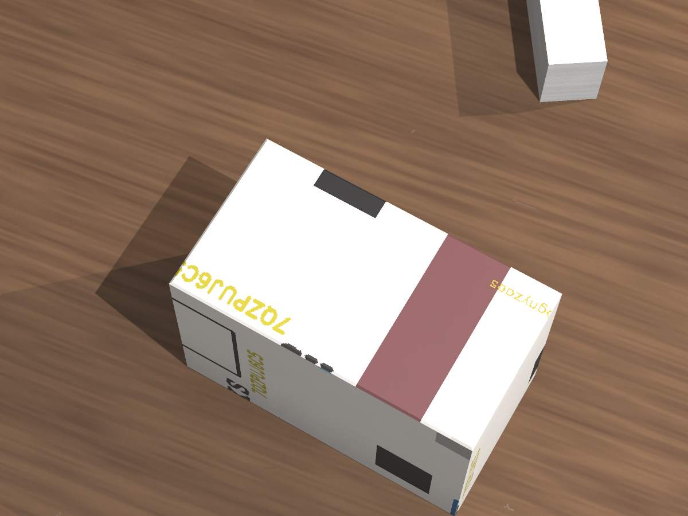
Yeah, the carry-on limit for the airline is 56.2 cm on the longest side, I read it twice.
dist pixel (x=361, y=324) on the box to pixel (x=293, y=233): 4 cm
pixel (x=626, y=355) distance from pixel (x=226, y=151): 17.6 cm
